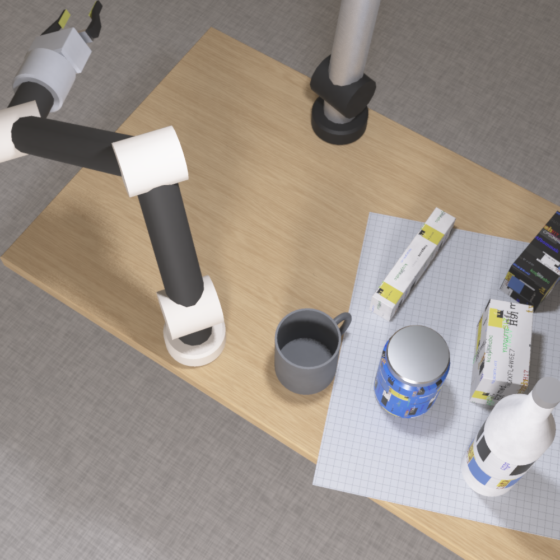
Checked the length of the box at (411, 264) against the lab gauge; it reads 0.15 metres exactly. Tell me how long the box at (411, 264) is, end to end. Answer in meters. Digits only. 0.15
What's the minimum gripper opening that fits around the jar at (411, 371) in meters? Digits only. 0.07
